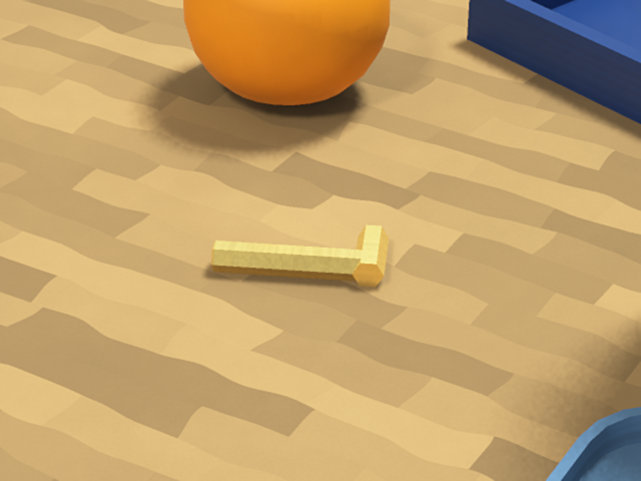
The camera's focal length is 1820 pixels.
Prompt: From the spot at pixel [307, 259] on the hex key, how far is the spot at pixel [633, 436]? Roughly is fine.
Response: Around 11 cm.

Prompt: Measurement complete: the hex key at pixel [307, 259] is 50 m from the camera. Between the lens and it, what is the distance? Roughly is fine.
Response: I think there's been a mix-up: it looks like 50 cm, not 50 m.

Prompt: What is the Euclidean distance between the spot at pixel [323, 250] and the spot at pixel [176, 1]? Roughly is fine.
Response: Around 18 cm.

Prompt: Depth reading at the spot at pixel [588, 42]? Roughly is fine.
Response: Around 59 cm.

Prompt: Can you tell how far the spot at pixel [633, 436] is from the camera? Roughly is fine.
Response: Around 44 cm.

